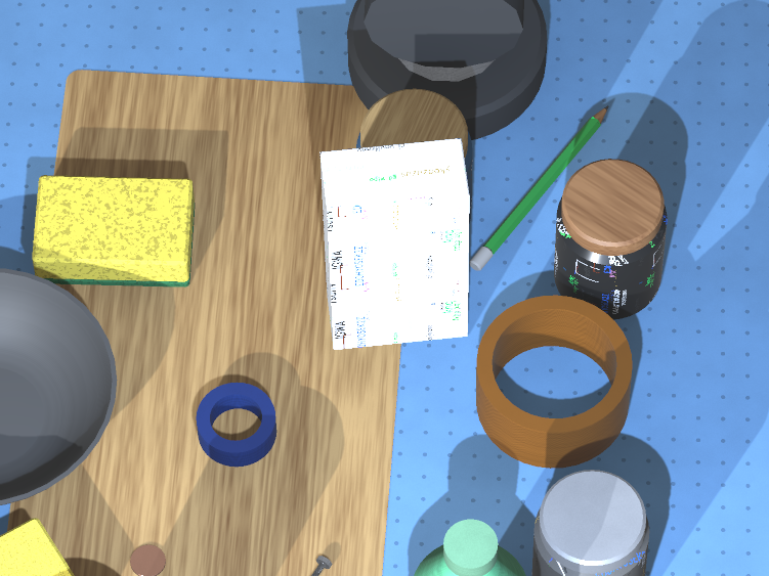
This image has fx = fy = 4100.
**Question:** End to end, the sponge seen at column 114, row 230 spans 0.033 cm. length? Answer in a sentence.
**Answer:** It looks closer to 10 cm, so I'd double-check that 0.033 cm.

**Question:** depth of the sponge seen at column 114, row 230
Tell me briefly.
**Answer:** Around 255 cm.

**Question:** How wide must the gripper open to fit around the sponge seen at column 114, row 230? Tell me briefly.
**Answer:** Around 7 cm, I'd say.

